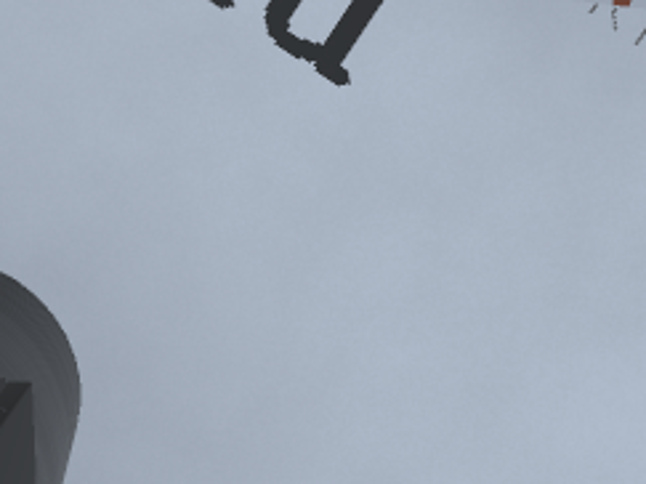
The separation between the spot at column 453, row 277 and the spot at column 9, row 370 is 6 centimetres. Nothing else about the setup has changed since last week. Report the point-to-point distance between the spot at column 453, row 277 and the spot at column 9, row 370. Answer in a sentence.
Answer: I get 6 centimetres.
